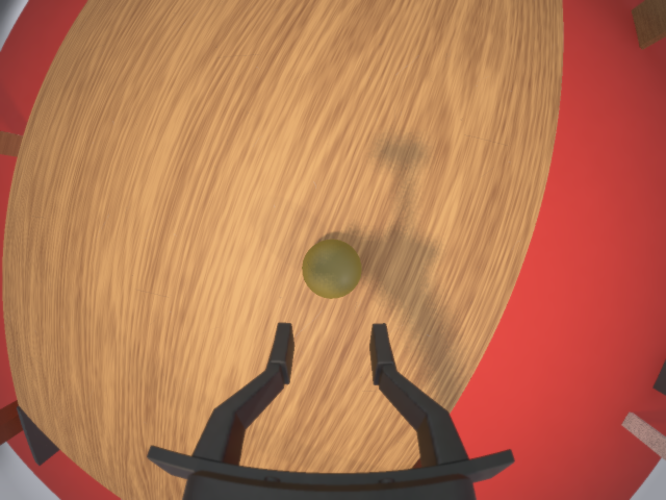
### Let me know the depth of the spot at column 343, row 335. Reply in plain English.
About 36.3 centimeters from the camera.

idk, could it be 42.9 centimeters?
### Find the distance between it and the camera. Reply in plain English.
Estimated at 36.3 centimeters.

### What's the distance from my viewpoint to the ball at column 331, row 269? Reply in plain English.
Estimated at 29 centimeters.

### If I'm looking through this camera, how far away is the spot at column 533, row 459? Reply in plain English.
It's roughly 111.9 centimeters from the lens.

